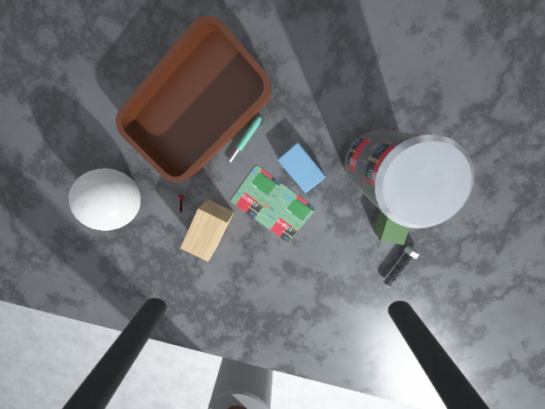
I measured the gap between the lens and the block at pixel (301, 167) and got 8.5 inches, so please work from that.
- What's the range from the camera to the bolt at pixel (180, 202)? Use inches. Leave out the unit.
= 9.4
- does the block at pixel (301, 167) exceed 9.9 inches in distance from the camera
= no
